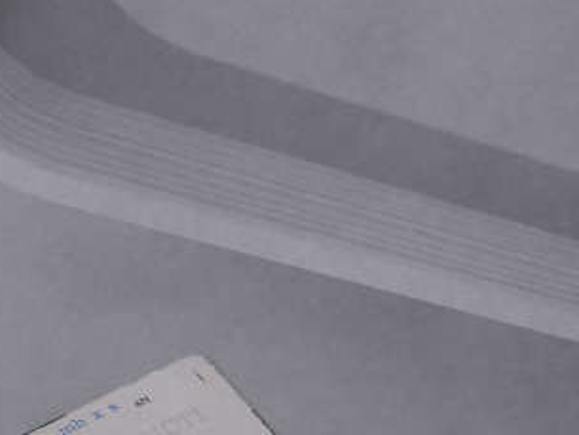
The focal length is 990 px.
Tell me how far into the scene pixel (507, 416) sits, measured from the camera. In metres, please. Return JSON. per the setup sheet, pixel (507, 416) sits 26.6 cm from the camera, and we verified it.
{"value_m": 0.266}
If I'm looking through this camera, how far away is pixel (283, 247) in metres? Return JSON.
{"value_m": 0.186}
